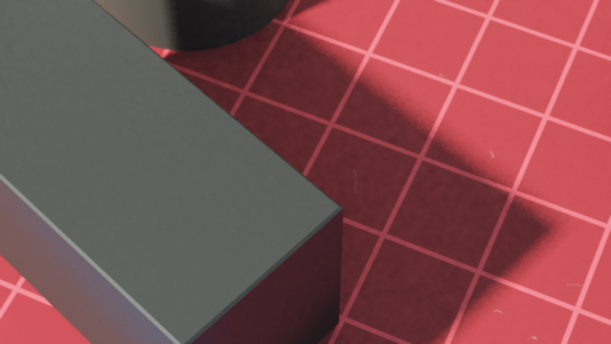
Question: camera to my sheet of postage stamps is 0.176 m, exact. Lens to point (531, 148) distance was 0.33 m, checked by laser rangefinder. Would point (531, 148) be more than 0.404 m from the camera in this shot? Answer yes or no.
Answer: no

